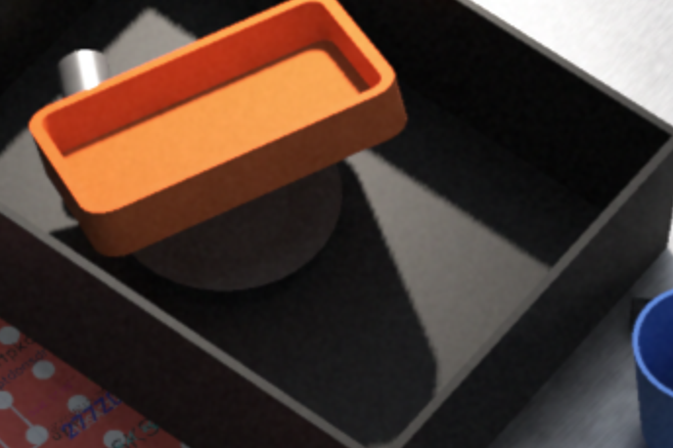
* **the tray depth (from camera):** 2.71m
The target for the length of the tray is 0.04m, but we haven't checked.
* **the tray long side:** 0.21m
